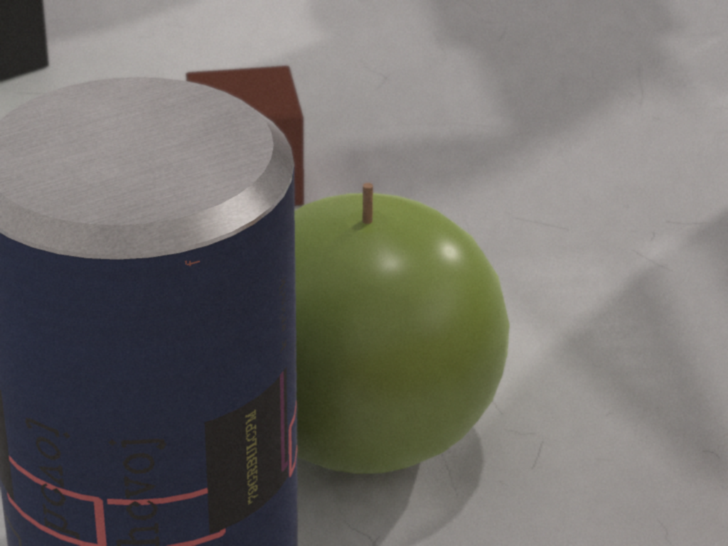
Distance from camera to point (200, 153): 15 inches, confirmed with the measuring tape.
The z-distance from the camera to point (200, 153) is 15 inches.
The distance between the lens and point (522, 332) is 21.2 inches.
